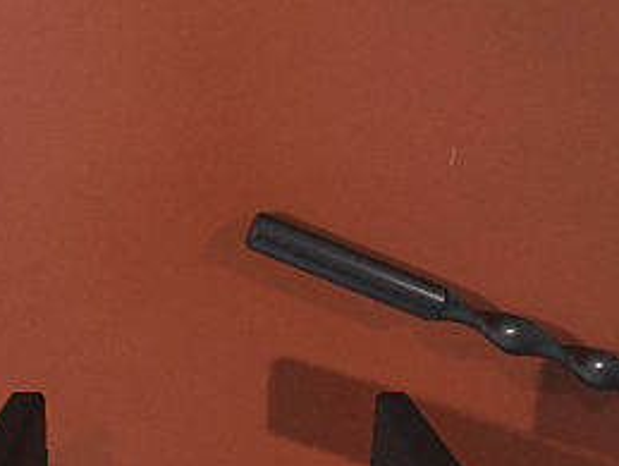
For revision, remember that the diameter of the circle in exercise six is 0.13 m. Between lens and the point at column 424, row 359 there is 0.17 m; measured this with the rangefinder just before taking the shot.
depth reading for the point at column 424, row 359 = 0.17 m.
